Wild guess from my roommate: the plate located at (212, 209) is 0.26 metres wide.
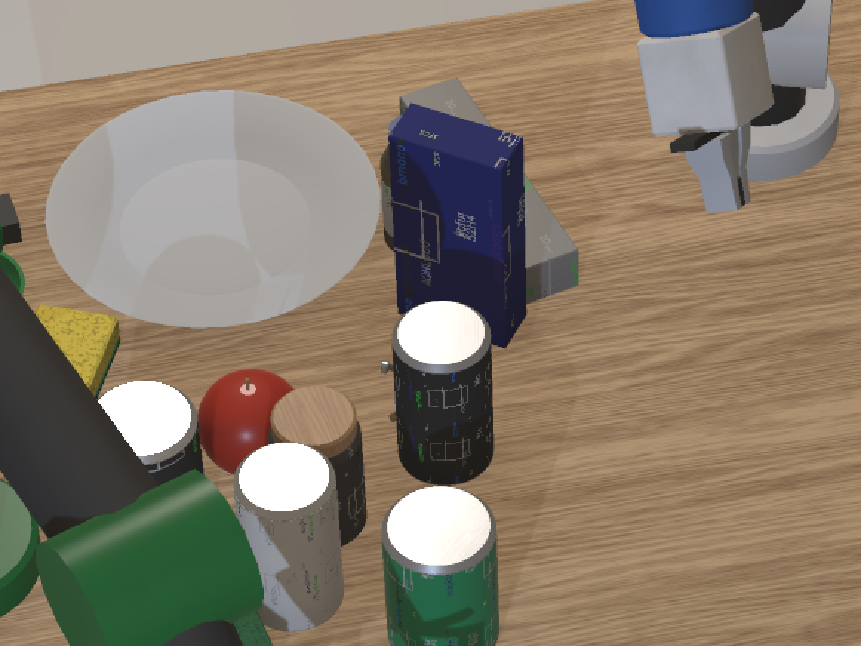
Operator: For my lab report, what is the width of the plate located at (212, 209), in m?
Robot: 0.24 m
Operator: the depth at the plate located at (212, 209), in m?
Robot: 2.84 m
